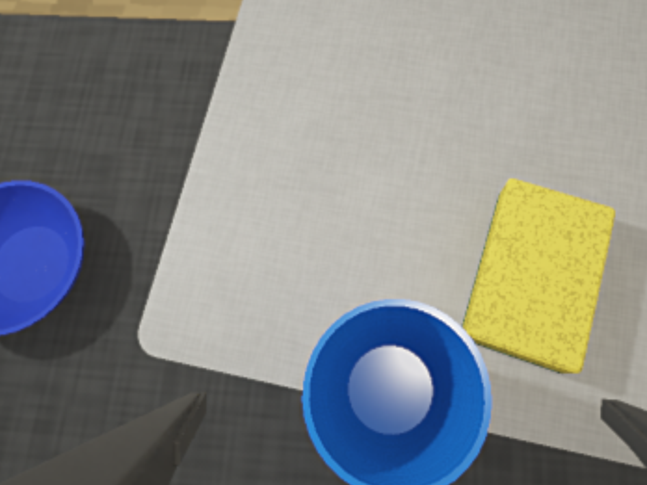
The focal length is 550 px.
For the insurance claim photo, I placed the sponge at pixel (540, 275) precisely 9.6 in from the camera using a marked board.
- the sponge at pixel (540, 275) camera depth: 9.6 in.
